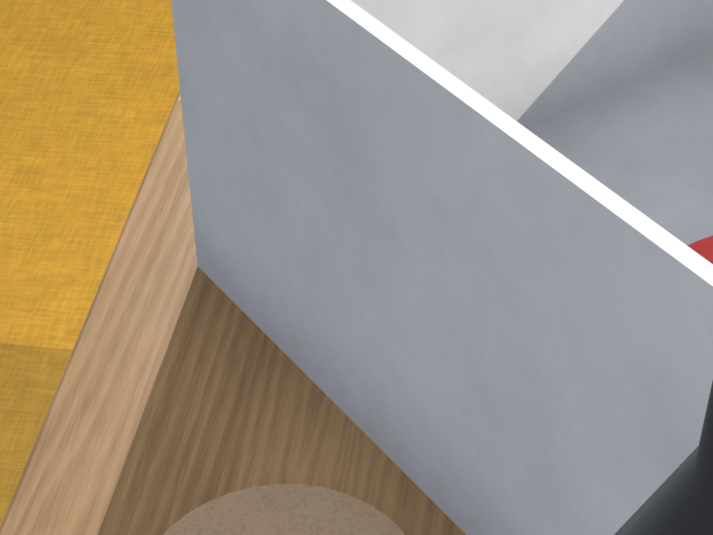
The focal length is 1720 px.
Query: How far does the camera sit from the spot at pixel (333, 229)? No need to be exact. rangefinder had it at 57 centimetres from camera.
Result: 57 centimetres.
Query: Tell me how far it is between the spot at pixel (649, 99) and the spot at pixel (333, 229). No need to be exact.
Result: 25 centimetres.
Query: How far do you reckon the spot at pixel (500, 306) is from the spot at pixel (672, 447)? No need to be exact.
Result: 7 centimetres.
